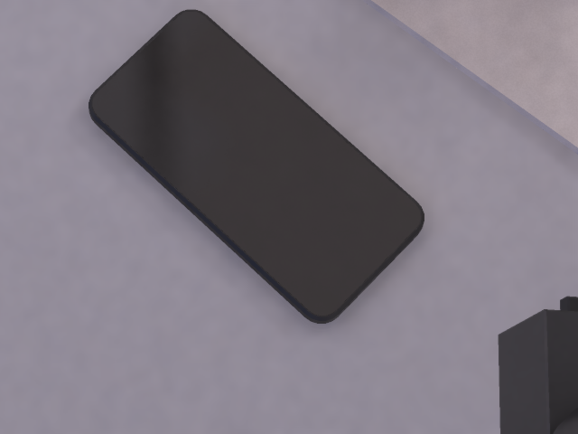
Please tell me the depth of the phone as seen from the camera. 80.4 cm
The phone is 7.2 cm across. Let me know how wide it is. 7.2 cm
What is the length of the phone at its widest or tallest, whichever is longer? 14.8 cm
